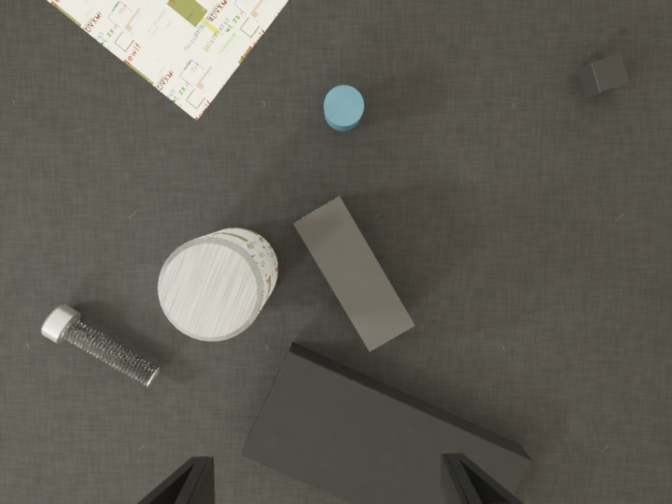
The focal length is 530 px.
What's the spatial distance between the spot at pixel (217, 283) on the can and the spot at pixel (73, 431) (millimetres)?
251
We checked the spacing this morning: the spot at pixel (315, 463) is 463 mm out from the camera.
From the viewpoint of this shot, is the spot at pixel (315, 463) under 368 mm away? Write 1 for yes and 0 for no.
0
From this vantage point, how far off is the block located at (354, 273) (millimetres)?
431
